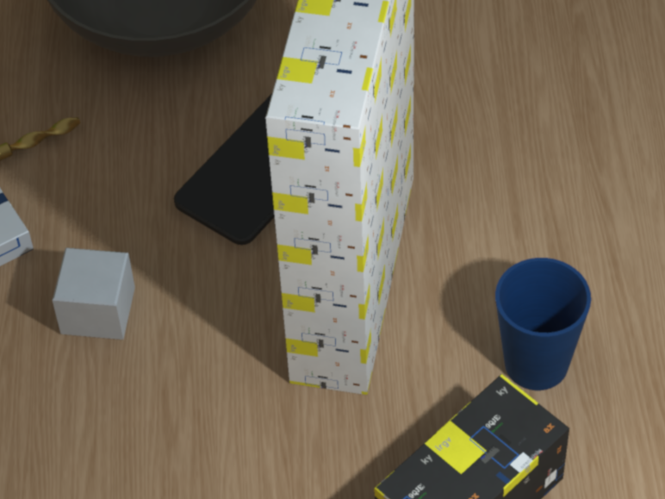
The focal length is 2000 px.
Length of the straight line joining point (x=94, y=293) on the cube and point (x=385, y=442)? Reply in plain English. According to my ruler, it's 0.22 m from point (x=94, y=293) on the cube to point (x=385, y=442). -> From what you told me, 0.22 m.
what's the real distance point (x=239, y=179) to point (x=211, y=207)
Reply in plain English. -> 0.03 m
